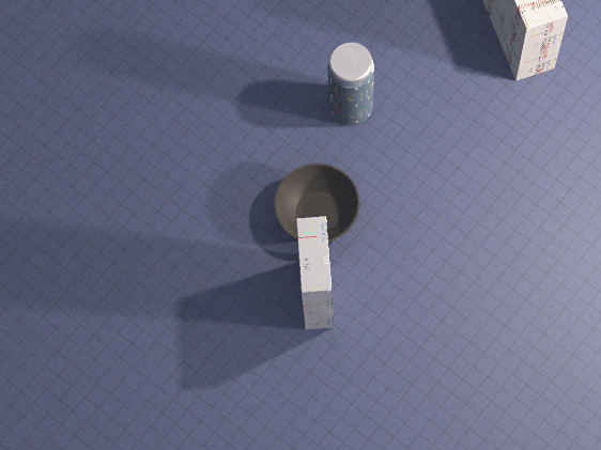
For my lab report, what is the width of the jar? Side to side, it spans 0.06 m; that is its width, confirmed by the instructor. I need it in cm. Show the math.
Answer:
Actual size ≈ 6.0 cm, as given
There's nothing to calculate: the width is 6.0 cm.
